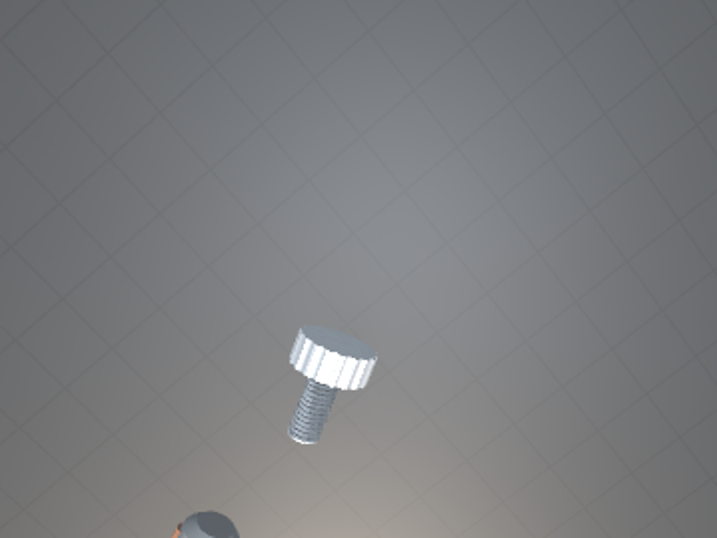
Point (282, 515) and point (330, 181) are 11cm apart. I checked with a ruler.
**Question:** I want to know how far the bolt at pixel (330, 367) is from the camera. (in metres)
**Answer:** 0.162 m

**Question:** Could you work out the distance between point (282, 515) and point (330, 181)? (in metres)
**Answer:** 0.11 m

